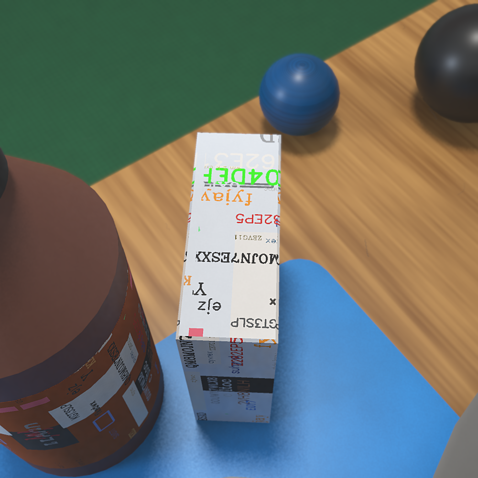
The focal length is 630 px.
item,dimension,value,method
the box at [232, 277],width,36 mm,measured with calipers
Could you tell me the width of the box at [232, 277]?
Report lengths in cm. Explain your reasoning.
Real size ≈ 3.6 cm, as given
Answer: 3.6 cm
